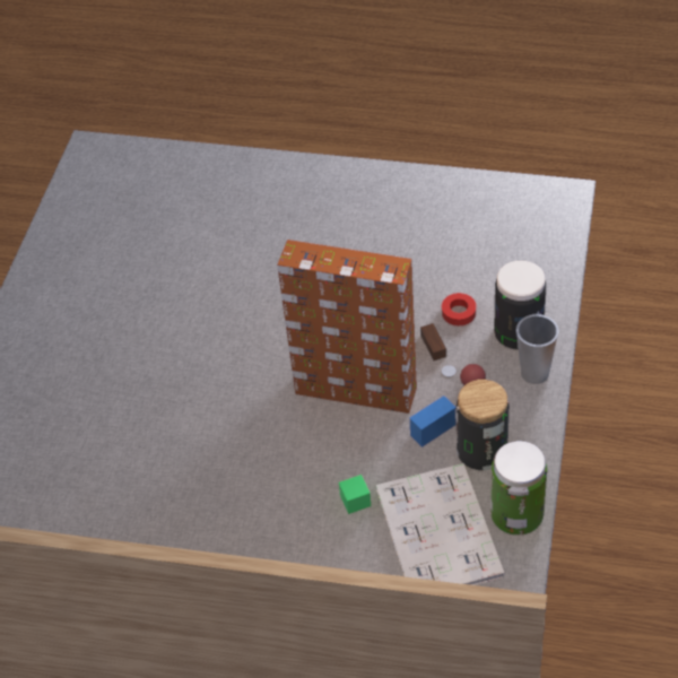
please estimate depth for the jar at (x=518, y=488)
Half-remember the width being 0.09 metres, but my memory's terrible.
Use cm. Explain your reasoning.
True size ≈ 7.8 cm
Edges: (492, 487), (545, 489)
Size in pixels = √((545 - 492)² + (489 - 487)²) = 53 px
Focal length ≈ 1480 px
Depth = focal length · true size / size in pixels = 1480 · 7.8 / 53 = 217.8 cm
